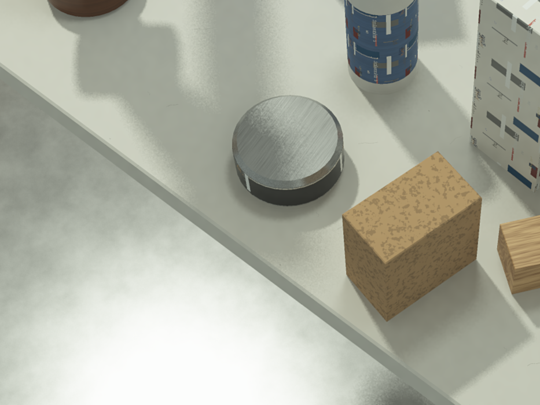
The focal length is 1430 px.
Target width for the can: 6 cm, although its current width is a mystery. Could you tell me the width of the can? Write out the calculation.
Depth: about 108.7 cm
Edge pixels: (233, 154), (343, 147)
Size in pixels = sqrt((343 - 233)^2 + (154 - 147)^2) = 110 px
Real size = depth * size in pixels / focal length = 108.7 * 110 / 1430 = 8.4 cm
